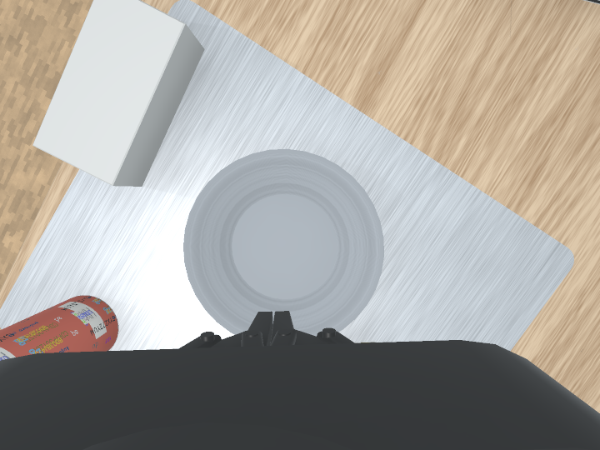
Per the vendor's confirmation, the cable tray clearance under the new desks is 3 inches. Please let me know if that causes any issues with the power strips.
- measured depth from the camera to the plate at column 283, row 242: 11 inches.
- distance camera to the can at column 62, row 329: 9 inches.
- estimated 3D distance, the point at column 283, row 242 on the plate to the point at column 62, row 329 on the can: 6 inches.
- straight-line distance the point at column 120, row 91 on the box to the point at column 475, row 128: 10 inches.
